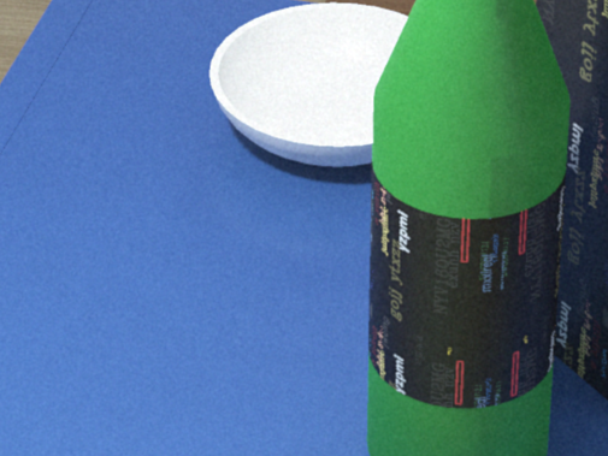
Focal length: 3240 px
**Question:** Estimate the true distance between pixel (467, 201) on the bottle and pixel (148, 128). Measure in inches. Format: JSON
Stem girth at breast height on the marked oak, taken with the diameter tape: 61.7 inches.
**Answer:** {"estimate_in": 10.4}

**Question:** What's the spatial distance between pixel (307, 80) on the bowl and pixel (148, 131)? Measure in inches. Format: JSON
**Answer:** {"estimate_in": 2.6}

